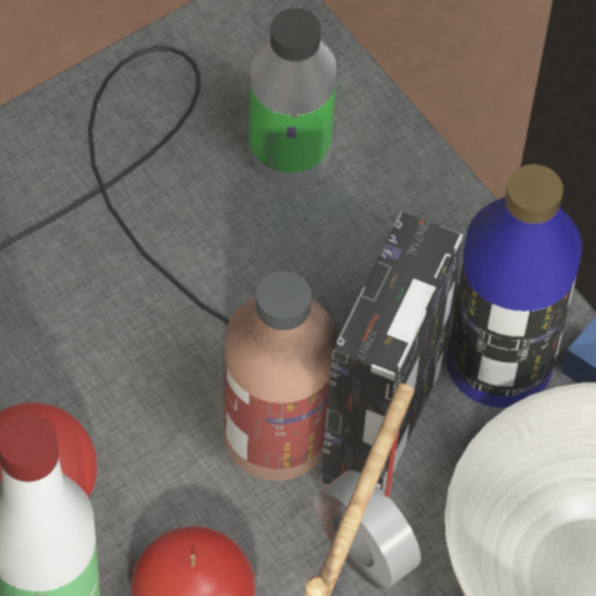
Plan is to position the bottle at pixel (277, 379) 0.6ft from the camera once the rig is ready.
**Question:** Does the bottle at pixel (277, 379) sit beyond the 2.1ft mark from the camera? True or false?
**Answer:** true

